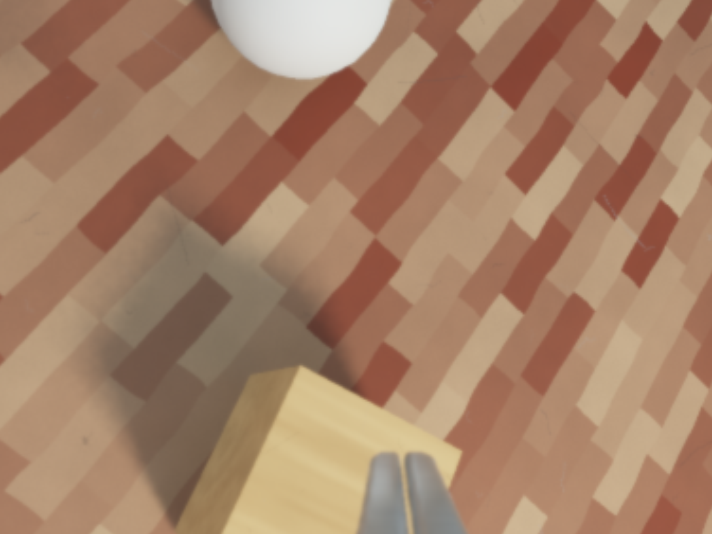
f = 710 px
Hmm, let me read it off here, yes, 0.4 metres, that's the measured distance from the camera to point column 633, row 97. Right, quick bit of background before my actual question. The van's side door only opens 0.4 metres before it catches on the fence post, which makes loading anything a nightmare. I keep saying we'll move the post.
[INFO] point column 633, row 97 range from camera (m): 0.4
